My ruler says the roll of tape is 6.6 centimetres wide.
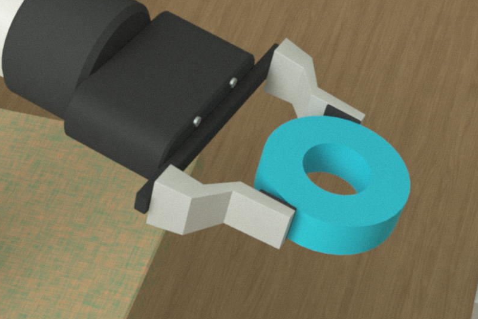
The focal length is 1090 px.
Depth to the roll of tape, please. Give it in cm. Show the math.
Real size ≈ 6.6 cm (given)
Endpoints: (261, 158), (401, 212)
Size in pixels = √((401 − 261)² + (212 − 158)²) = 150 px
Distance from the camera = focal length × real size / size in pixels = 1090 × 6.6 / 150 = 48.0 cm
